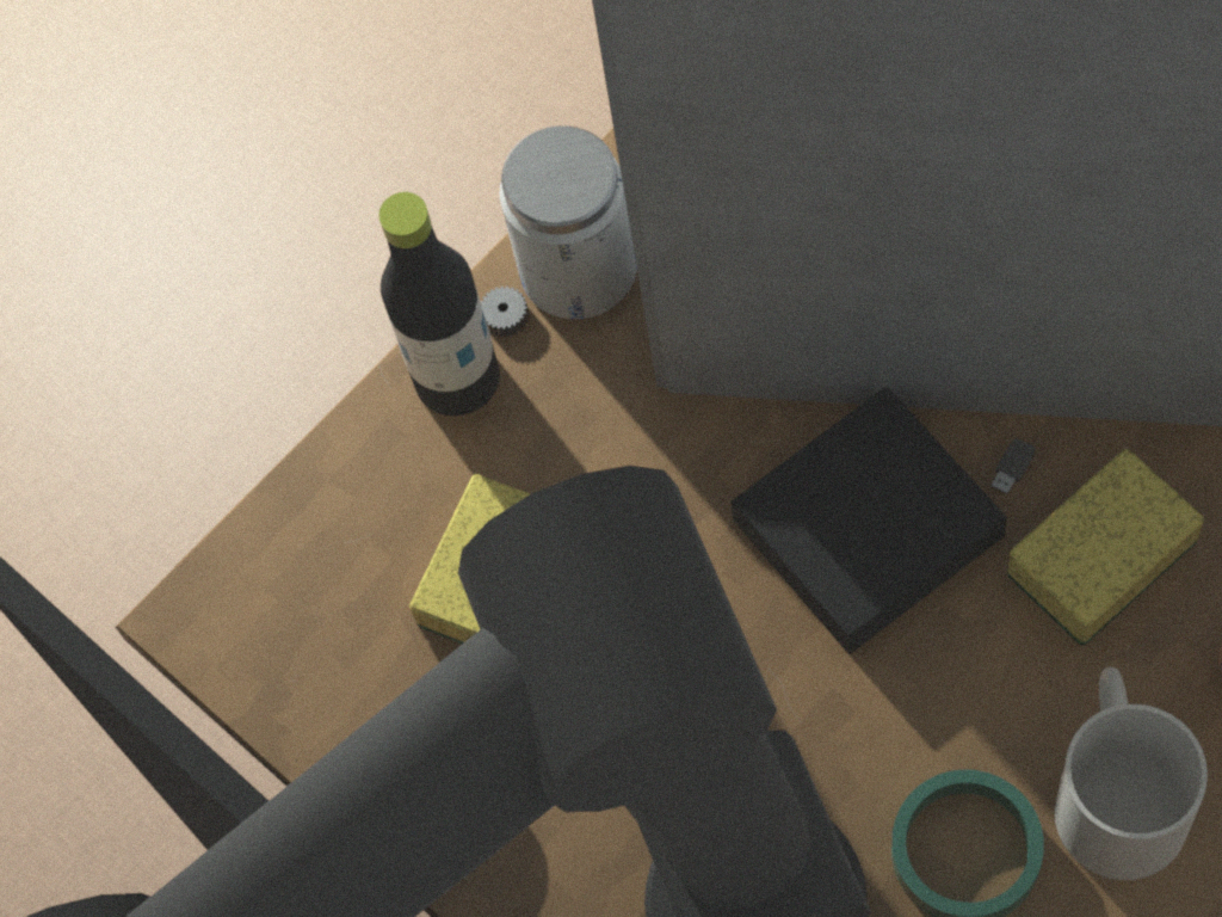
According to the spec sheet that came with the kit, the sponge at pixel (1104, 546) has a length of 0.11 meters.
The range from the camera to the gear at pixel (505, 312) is 1.75 meters.
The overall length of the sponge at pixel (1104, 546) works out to 0.11 meters.
